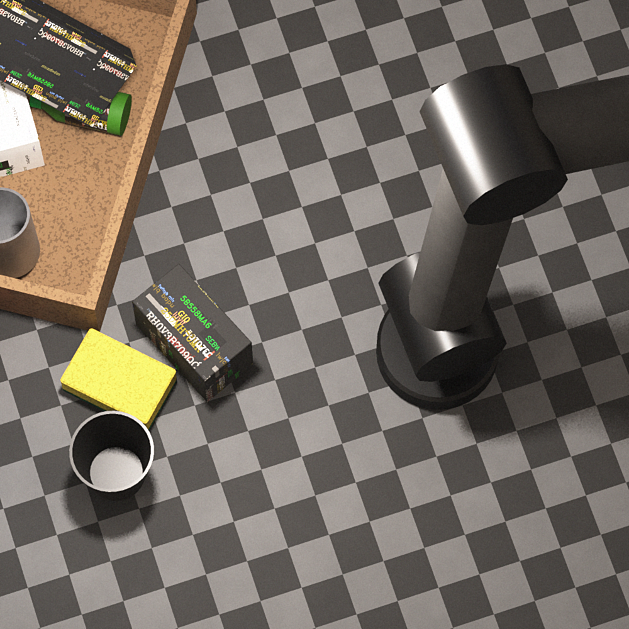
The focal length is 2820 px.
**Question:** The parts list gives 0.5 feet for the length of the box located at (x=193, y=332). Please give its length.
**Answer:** 0.5 feet

